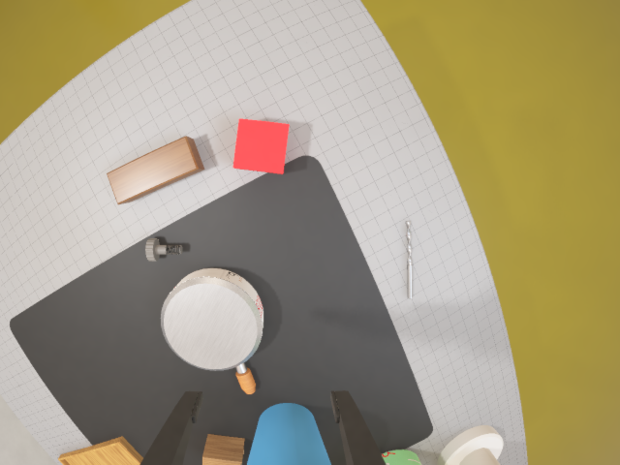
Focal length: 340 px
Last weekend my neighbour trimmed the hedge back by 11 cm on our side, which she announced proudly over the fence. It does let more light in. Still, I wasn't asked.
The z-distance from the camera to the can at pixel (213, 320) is 26 cm.
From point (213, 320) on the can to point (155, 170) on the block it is 13 cm.
